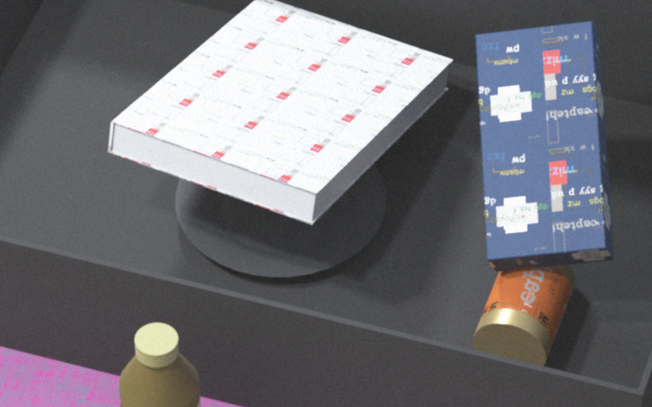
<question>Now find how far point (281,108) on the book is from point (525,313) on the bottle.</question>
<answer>The distance is about 0.25 metres.</answer>
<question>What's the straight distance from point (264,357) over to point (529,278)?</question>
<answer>roughly 0.21 metres</answer>
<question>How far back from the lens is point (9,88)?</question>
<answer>Roughly 2.71 metres.</answer>
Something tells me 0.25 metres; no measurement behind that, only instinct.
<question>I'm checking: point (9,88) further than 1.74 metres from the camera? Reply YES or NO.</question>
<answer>YES.</answer>
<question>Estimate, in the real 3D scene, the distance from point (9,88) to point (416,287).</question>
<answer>Roughly 0.39 metres.</answer>
